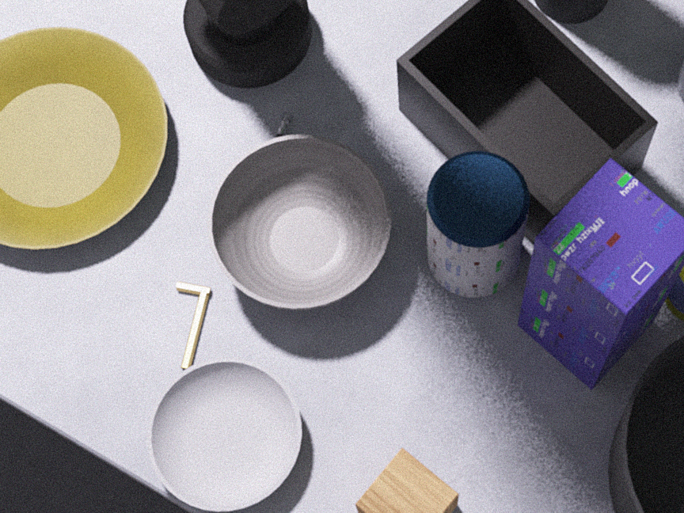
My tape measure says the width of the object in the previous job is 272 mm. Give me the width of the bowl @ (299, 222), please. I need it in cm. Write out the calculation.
Distance from the camera ≈ 100.4 cm
Edge pixels: (207, 222), (390, 222)
Apparent span = 390 - 207 = 183 px
Focal length ≈ 1450 px
Actual span = distance from the camera * apparent span / focal length = 100.4 * 183 / 1450 = 12.7 cm
